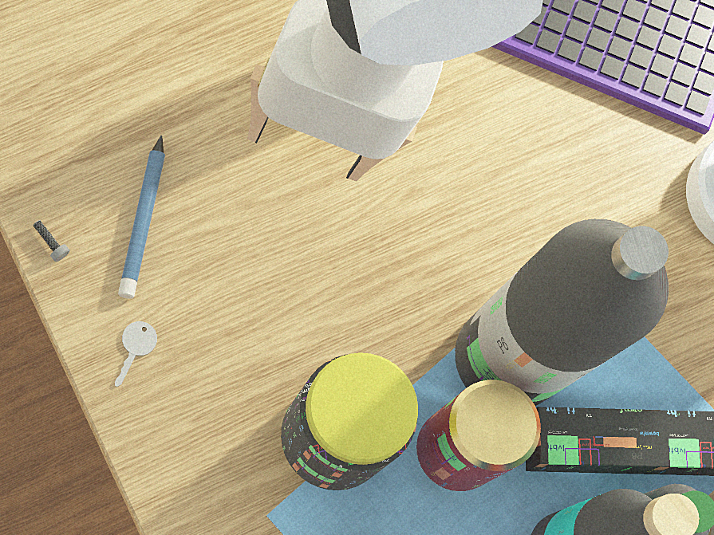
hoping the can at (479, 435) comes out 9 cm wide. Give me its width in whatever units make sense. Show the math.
Distance: about 111.4 cm
Opposite edges: (453, 399), (503, 474)
Apparent span = sqrt((503 - 453)^2 + (474 - 399)^2) = 90 px
Focal length: about 1570 px
True span = distance * apparent span / focal length = 111.4 * 90 / 1570 = 6.4 cm
